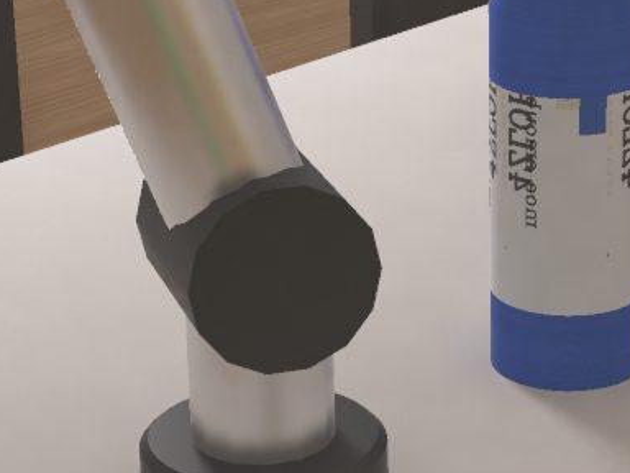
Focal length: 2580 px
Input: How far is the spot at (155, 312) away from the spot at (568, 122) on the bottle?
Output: Just about 27.3 cm.
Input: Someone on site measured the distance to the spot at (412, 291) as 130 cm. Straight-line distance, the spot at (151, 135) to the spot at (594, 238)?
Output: It comes to 25.2 cm.
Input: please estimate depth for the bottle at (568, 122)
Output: 113.7 cm from the camera.
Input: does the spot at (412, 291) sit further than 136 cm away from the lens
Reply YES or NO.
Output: NO
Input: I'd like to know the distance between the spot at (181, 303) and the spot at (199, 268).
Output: I get 3.3 cm.
